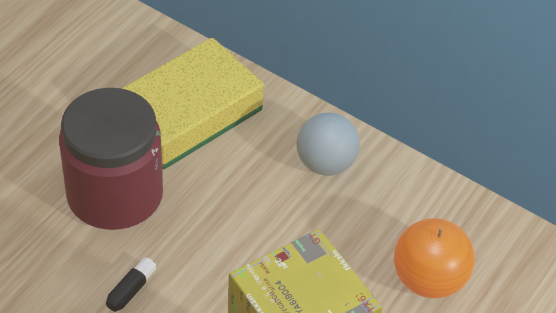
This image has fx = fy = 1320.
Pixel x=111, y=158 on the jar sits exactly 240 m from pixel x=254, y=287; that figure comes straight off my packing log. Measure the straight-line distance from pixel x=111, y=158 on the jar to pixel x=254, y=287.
About 237 millimeters, going by the photo. Is 240 m a typo?
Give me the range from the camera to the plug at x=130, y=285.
~1041 millimeters
